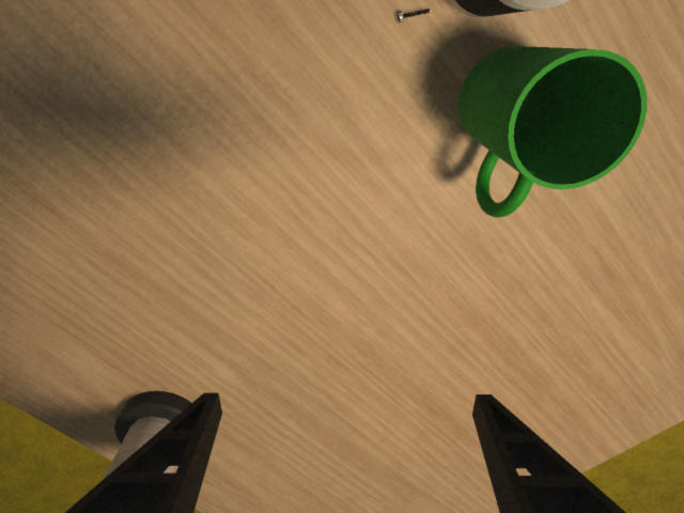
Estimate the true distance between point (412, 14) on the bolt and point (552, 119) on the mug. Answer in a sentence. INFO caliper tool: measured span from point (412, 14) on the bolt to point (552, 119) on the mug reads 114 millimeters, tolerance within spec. It comes to 114 millimeters.
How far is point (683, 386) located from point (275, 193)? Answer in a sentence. I get 418 millimeters.
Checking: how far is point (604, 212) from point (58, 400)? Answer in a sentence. I get 503 millimeters.
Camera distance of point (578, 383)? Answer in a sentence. The camera is 407 millimeters from point (578, 383).
